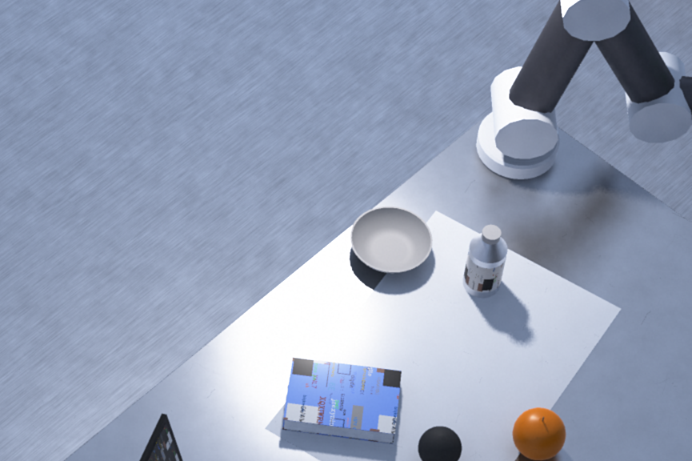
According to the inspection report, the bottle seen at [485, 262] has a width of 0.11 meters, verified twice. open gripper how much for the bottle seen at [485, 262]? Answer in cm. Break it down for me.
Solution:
Physical span = 11.0 cm (given)
Answer: 11.0 cm
